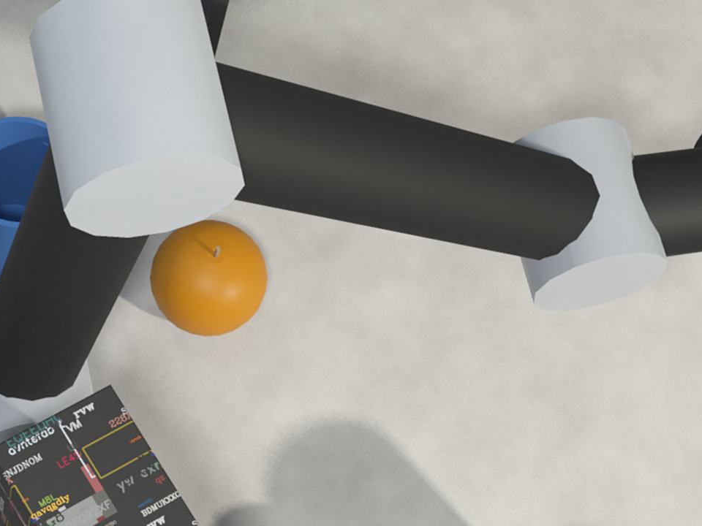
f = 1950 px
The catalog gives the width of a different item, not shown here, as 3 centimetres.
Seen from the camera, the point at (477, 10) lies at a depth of 124.5 centimetres.
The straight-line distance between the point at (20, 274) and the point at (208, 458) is 31.7 centimetres.
